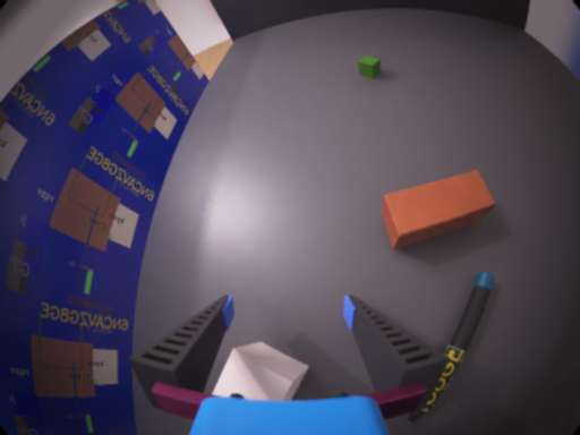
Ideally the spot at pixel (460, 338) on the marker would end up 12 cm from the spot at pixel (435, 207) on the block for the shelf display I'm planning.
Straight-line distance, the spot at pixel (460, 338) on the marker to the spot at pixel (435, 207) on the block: 9.9 cm.
